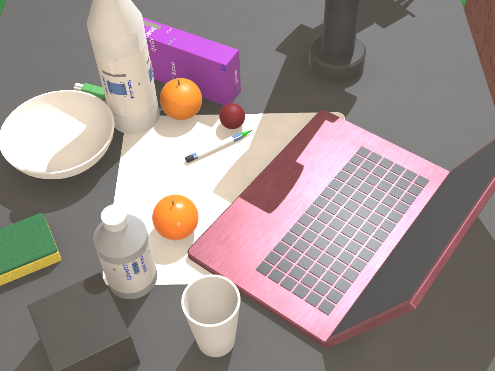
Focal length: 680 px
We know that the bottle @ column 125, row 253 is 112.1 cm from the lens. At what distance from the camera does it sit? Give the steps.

Distance from the camera = 112.1 cm (your figure)
Answer: 112.1 cm
